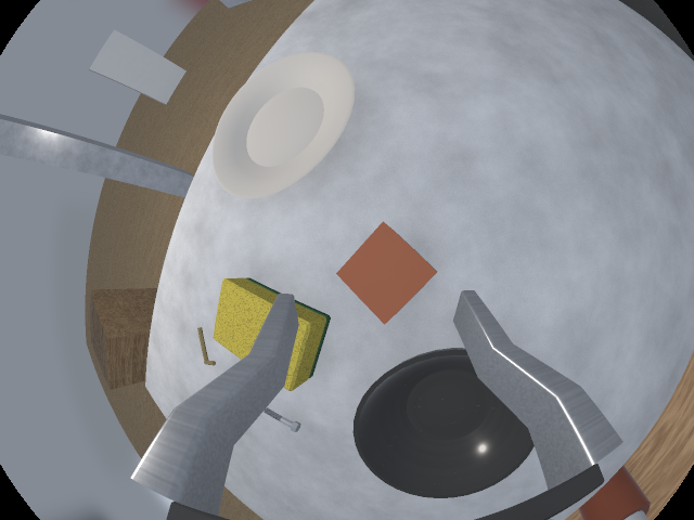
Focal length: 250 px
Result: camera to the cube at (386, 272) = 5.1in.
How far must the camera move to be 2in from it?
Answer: 3.1in
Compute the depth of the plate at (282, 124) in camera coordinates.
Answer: 8in
